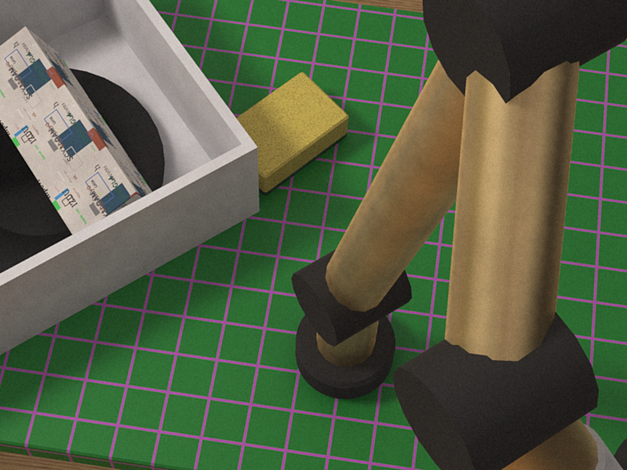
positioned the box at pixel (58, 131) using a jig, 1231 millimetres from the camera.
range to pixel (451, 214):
1320 millimetres
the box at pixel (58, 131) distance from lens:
1231 millimetres
